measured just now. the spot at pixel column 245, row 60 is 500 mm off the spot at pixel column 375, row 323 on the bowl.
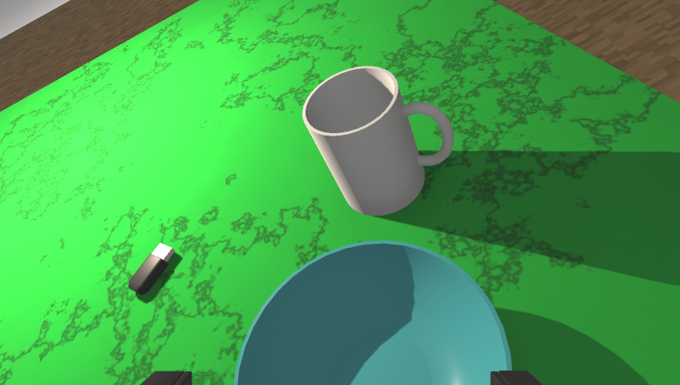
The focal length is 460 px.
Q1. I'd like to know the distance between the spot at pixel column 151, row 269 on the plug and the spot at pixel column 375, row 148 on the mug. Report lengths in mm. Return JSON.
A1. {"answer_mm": 278}

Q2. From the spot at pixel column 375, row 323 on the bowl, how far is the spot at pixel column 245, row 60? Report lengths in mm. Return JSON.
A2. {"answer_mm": 500}

